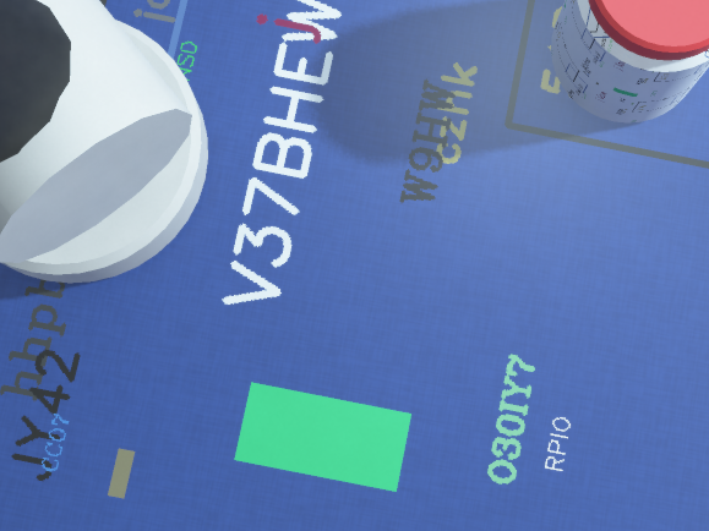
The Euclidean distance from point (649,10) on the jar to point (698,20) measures 20 mm.
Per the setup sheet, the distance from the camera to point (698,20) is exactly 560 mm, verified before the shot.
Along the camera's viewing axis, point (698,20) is 560 mm out.
